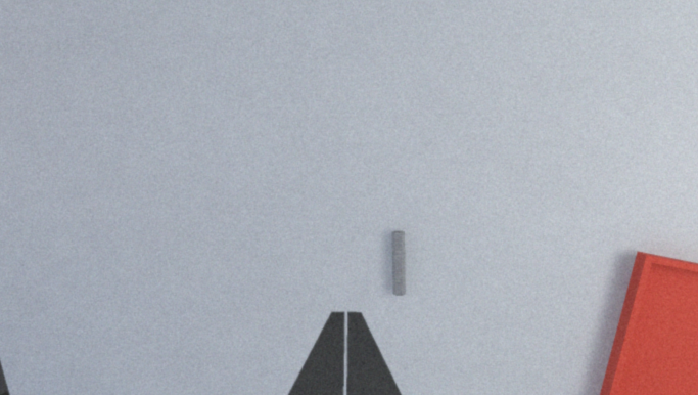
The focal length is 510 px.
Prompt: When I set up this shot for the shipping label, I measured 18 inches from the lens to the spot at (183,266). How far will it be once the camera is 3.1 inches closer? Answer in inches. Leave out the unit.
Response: 14.9

